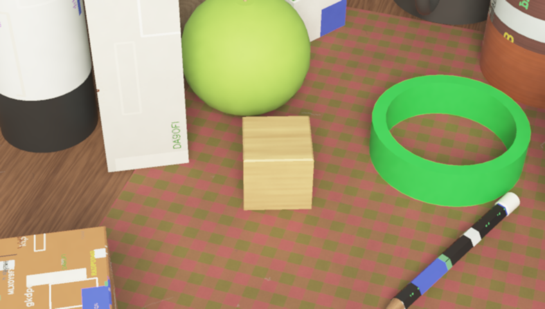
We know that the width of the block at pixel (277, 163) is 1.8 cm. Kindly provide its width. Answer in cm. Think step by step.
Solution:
Physical size = 1.8 cm, as given
Answer: 1.8 cm
